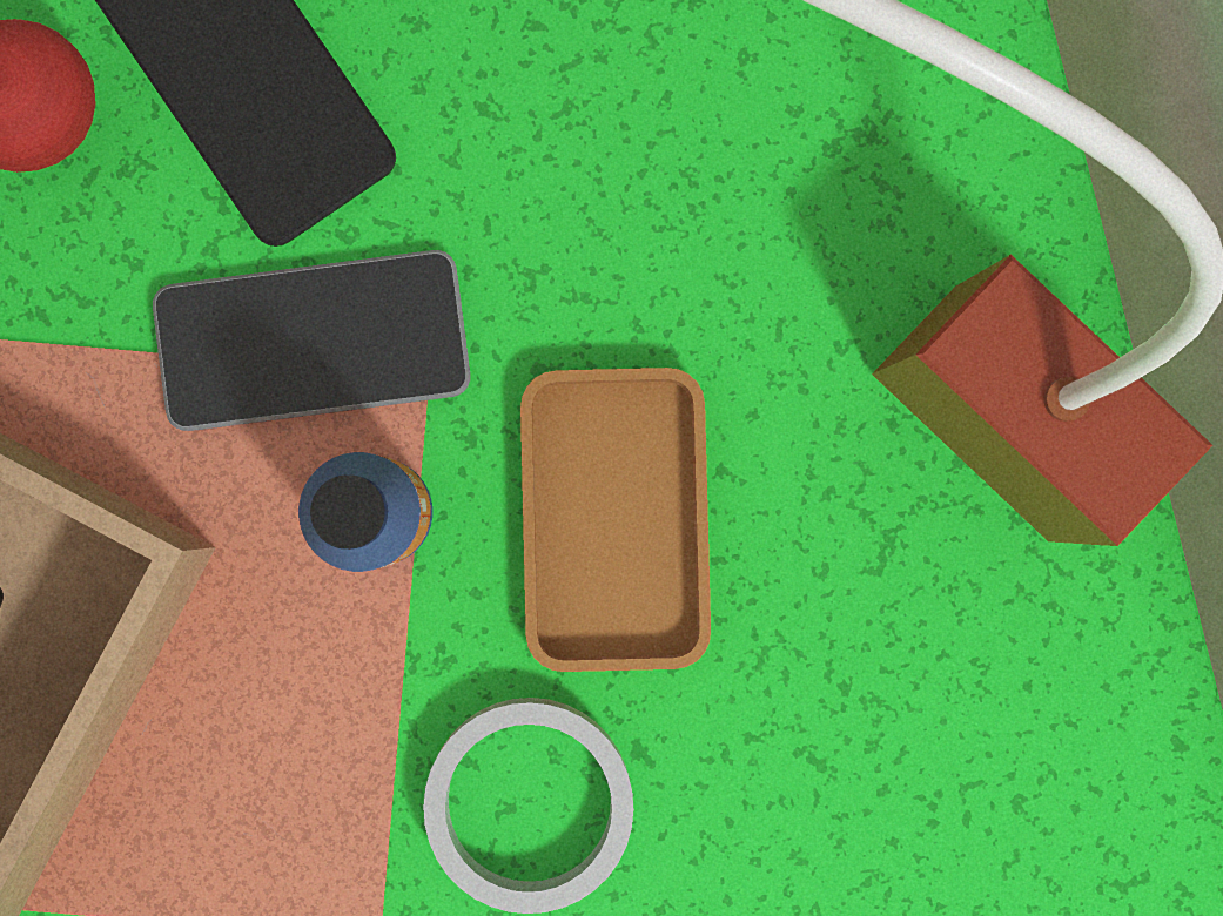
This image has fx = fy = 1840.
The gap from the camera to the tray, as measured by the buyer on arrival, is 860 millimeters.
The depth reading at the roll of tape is 837 millimeters.
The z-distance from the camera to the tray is 860 millimeters.
